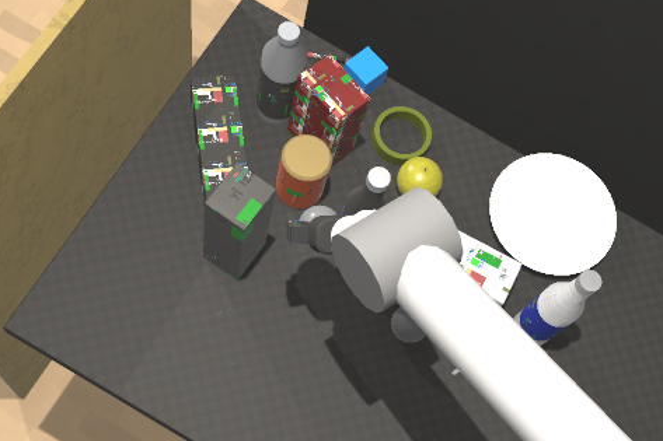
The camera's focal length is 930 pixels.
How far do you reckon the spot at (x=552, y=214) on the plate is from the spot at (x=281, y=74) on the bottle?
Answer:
The vector from the spot at (x=552, y=214) on the plate to the spot at (x=281, y=74) on the bottle has a length of 0.49 meters.
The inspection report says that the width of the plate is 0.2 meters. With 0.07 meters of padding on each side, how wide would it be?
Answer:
That would be 0.34 meters.
